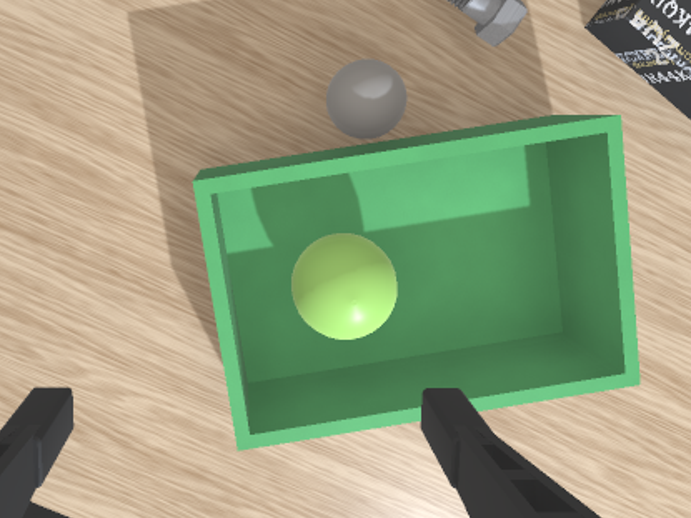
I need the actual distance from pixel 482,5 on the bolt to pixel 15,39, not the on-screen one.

They're about 256 millimeters apart.

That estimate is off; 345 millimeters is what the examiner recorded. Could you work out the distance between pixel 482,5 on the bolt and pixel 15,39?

The answer is 345 millimeters.

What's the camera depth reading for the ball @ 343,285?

389 millimeters.

